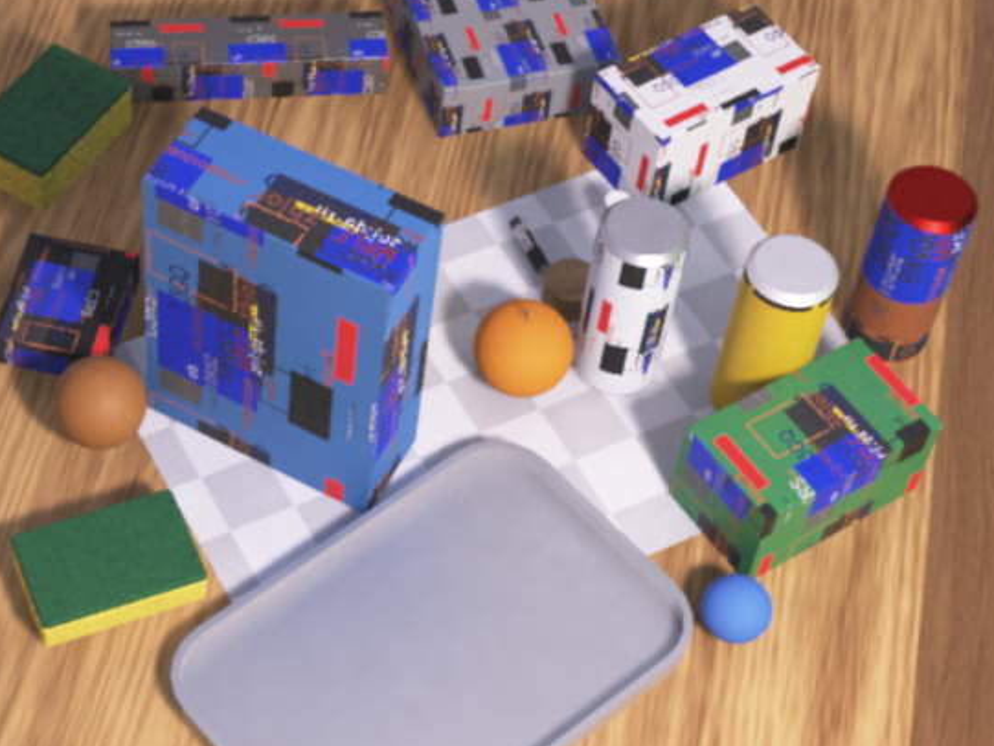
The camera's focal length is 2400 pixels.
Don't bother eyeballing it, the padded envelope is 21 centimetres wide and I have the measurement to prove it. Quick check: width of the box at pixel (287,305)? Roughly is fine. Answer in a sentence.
The box at pixel (287,305) has a width of 17 centimetres.
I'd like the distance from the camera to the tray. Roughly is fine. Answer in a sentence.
Measured from the camera, the tray is 136 centimetres away.
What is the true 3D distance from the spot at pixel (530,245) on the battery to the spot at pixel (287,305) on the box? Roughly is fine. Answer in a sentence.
The distance from the spot at pixel (530,245) on the battery to the spot at pixel (287,305) on the box is 28 centimetres.
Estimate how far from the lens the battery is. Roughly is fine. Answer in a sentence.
Along the camera's viewing axis, the battery is 155 centimetres out.
